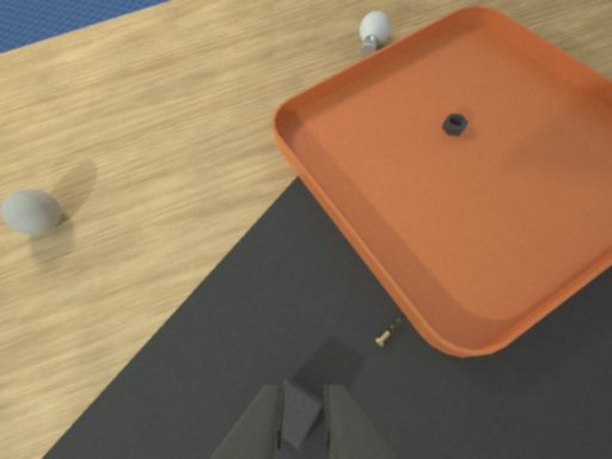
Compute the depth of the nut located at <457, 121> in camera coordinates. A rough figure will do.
Approx. 0.32 m
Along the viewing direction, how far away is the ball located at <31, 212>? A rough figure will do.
Approx. 0.29 m
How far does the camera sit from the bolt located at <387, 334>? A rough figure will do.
Approx. 0.24 m
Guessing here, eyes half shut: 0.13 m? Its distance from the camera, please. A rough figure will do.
Approx. 0.24 m
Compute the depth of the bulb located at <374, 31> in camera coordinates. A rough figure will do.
Approx. 0.36 m
